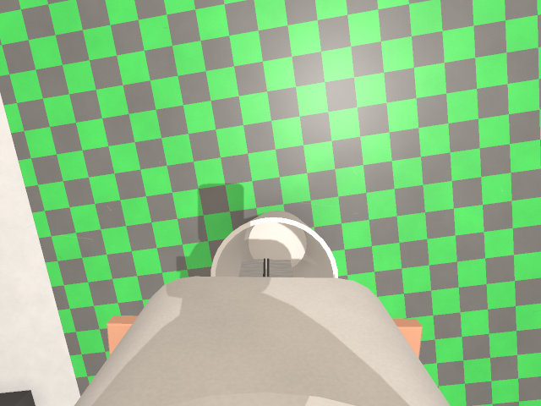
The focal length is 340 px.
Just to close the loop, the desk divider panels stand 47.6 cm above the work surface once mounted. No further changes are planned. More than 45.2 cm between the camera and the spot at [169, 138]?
No
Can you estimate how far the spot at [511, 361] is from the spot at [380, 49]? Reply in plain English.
Going straight from the spot at [380, 49] to the spot at [511, 361] covers 30.1 cm.
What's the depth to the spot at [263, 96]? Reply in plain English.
The depth of the spot at [263, 96] is 28.1 cm.
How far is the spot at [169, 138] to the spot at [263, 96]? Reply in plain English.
Between the spot at [169, 138] and the spot at [263, 96], the distance is 8.8 cm.
